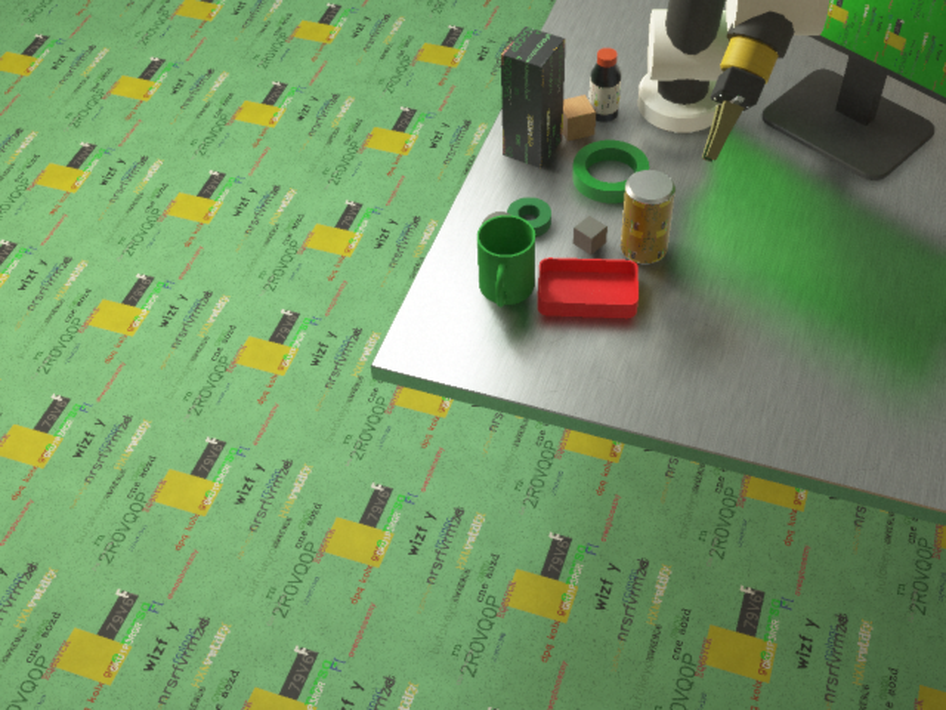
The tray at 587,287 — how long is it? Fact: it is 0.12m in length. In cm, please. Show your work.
Actual size = 12.0 cm (from the question)
Answer: 12.0 cm
